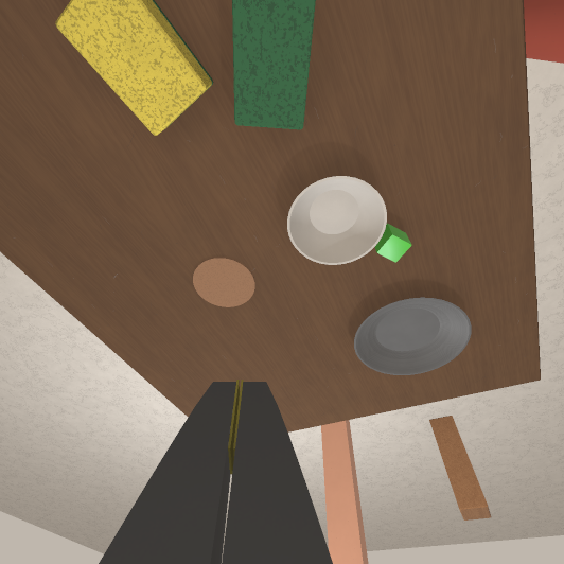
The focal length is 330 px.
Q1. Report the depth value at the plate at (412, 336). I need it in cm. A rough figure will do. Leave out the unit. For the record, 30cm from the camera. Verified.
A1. 30

